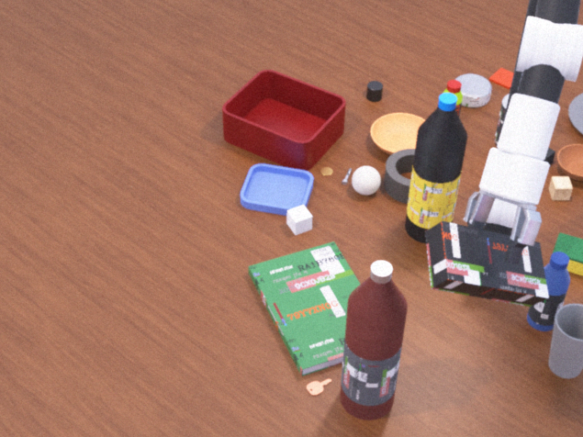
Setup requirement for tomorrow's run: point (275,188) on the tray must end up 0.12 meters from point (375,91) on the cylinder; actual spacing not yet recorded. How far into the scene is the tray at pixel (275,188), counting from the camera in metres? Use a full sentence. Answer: The tray at pixel (275,188) sits 1.97 meters from the camera.
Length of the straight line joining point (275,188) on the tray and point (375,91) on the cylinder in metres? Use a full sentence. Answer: Measured point to point, point (275,188) on the tray and point (375,91) on the cylinder are 0.36 meters apart.
